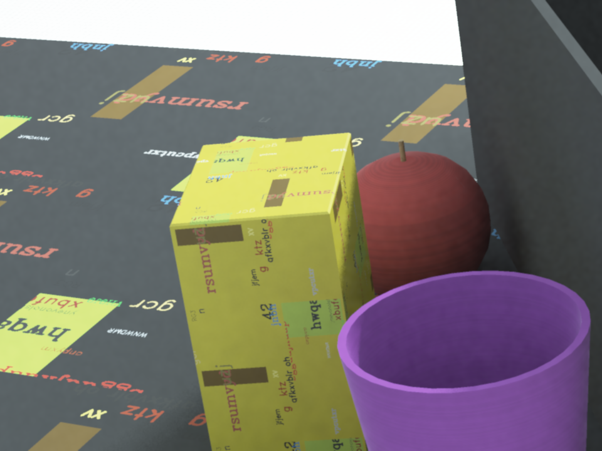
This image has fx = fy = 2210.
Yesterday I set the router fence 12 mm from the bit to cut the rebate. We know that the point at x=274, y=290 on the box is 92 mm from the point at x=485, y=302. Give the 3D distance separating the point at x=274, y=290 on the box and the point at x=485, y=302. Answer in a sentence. No need to estimate: it's 92 mm.
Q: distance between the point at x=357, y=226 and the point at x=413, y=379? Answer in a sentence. It comes to 112 mm.
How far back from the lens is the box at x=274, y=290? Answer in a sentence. The camera is 852 mm from the box at x=274, y=290.
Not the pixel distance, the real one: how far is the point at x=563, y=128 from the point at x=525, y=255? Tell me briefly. 157 mm
